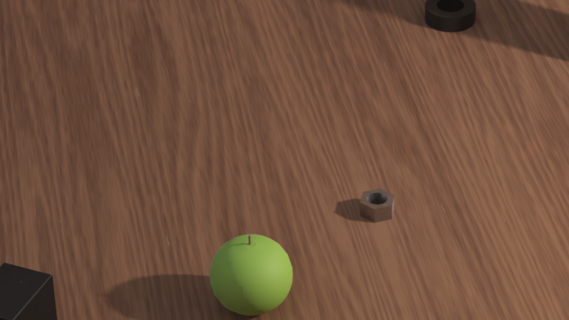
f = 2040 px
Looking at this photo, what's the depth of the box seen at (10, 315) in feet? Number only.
6

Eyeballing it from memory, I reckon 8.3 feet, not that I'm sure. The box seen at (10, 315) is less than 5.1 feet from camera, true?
no

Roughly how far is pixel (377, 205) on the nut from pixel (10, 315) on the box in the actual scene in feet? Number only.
1.3

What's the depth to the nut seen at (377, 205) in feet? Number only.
6.7

